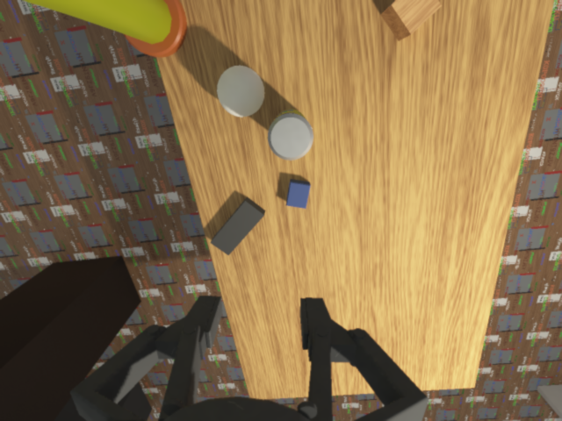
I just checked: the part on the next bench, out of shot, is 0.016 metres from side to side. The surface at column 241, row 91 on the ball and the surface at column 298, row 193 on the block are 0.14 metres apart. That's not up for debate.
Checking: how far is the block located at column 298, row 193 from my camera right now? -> Approx. 0.35 metres
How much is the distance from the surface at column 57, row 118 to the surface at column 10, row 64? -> Approx. 0.202 metres
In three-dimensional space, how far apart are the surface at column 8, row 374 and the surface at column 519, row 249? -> Approx. 1.77 metres
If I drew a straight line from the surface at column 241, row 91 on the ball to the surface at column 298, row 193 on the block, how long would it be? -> 0.14 metres
